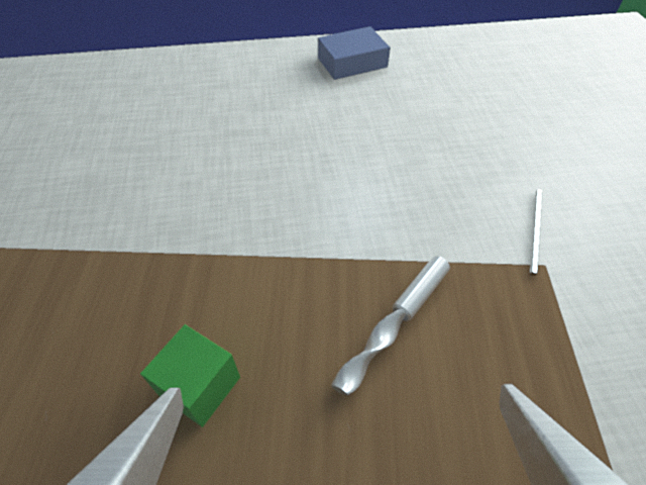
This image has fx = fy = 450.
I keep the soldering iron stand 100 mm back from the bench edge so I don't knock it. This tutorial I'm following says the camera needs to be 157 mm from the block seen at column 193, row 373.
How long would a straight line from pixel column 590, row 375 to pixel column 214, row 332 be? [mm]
roughly 211 mm
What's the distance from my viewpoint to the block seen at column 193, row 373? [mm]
roughly 211 mm
